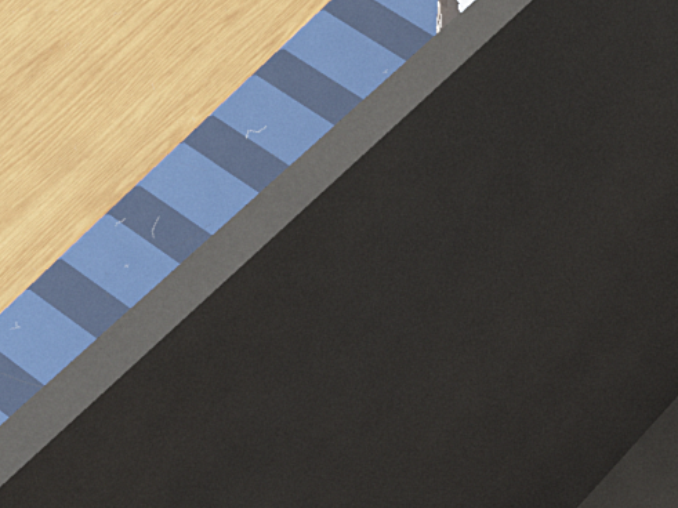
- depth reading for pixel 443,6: 37.6 centimeters
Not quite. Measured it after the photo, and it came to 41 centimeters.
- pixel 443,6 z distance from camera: 41 centimeters
